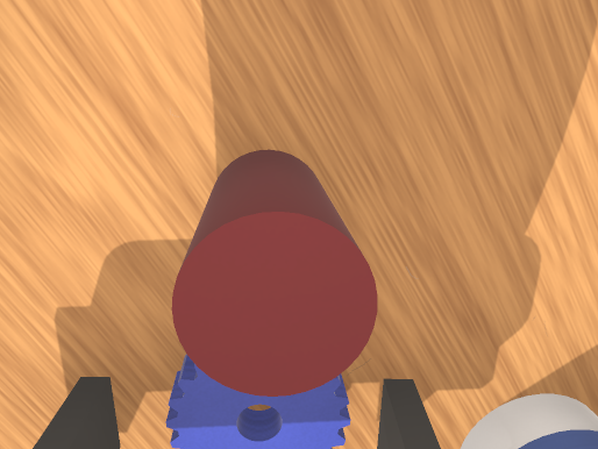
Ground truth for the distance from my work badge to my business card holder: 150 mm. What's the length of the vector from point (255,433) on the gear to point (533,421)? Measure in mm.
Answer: 76
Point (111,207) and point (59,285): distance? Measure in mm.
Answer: 25
